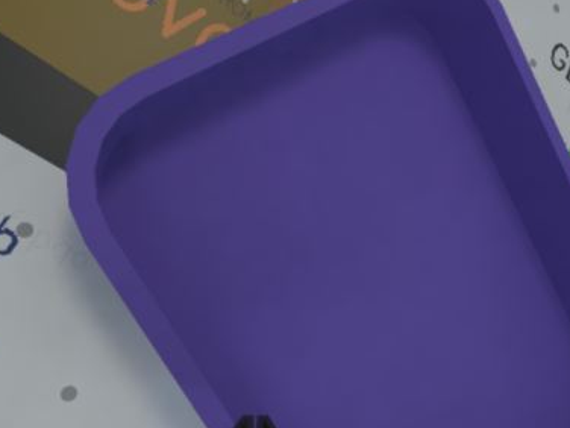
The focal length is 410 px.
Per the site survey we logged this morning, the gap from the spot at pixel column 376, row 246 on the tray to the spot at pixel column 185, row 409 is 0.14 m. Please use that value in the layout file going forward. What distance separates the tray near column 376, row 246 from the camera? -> 0.251 m
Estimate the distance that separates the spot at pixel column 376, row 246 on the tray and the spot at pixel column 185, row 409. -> 0.14 m
